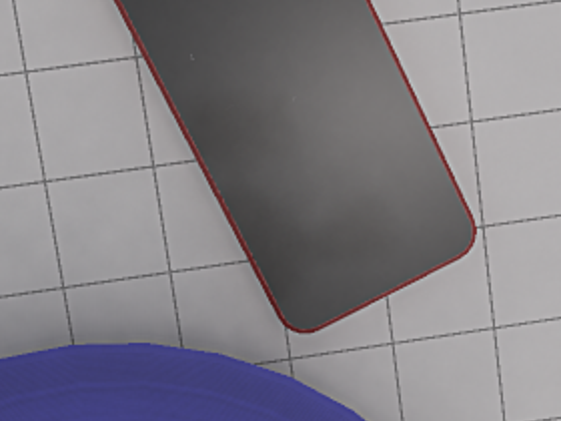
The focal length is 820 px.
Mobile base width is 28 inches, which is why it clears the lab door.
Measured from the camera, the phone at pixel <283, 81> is 10 inches away.
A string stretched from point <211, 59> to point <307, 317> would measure 3 inches.
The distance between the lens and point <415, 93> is 10 inches.
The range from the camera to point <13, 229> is 10 inches.
